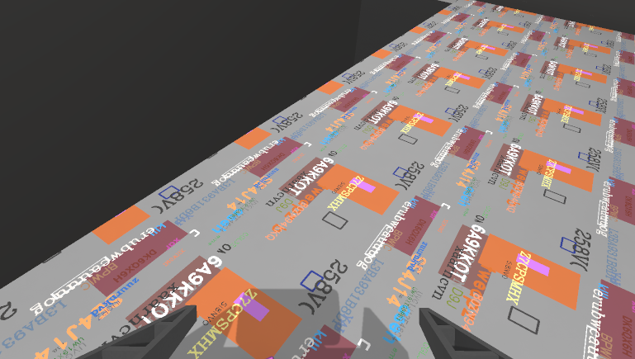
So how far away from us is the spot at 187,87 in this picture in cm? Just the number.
74.8

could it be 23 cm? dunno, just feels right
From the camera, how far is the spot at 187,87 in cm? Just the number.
74.8

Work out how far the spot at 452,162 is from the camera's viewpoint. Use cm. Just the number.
42.5

